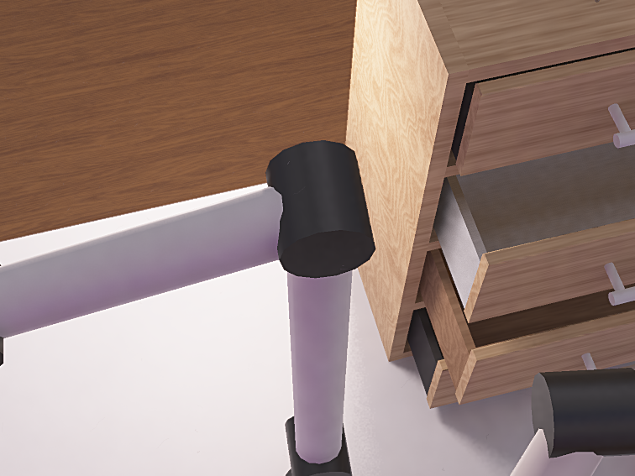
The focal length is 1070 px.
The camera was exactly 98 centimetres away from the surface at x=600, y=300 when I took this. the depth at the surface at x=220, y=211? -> About 53.6 centimetres.
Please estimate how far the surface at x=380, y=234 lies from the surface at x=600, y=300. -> About 20.7 centimetres.
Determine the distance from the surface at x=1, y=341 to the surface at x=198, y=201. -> About 62.6 centimetres.
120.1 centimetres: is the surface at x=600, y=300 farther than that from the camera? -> No.
